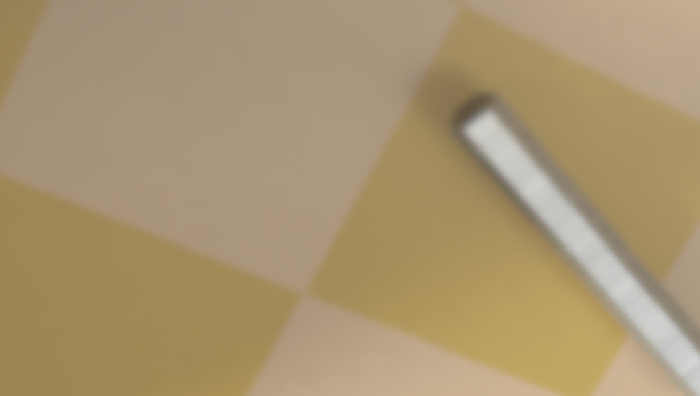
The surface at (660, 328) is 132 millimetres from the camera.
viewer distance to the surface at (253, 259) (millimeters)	131
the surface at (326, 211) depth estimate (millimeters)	130
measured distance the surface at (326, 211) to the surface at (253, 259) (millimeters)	8
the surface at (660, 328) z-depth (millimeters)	132
